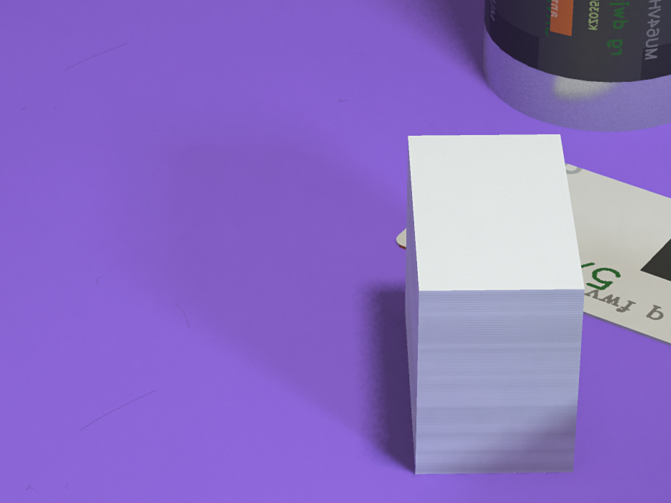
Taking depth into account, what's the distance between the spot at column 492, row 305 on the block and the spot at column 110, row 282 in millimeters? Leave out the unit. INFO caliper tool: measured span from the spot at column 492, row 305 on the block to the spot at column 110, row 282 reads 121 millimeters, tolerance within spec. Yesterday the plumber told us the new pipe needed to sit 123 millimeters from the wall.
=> 121
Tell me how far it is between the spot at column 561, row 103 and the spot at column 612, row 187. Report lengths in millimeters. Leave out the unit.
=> 33
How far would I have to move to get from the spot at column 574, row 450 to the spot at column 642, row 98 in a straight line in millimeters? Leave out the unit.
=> 143
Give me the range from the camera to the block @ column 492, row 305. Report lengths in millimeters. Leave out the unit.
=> 566
